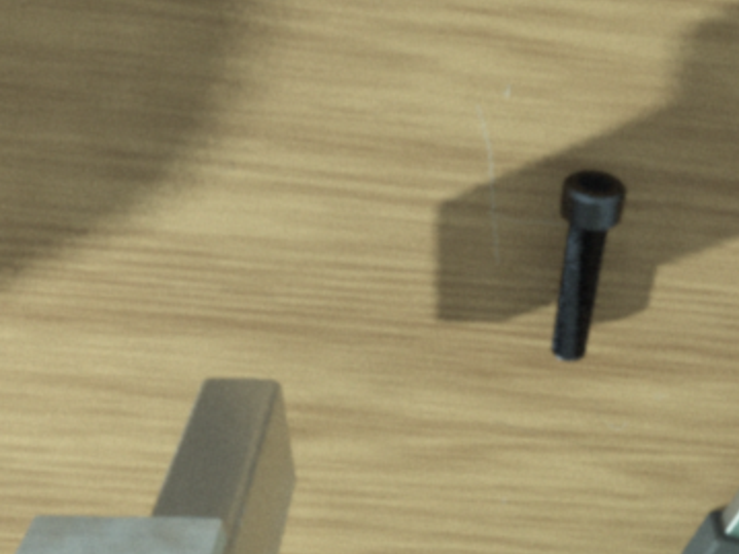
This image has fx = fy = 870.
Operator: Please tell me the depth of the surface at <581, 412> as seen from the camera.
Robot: The camera depth at the surface at <581, 412> is 16 cm.
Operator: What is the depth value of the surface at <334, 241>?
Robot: The distance from the camera to the surface at <334, 241> is 14 cm.
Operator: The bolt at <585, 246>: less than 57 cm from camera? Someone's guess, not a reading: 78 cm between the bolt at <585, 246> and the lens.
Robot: Yes.
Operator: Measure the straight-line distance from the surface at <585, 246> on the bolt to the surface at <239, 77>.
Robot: The surface at <585, 246> on the bolt and the surface at <239, 77> are 6 cm apart.
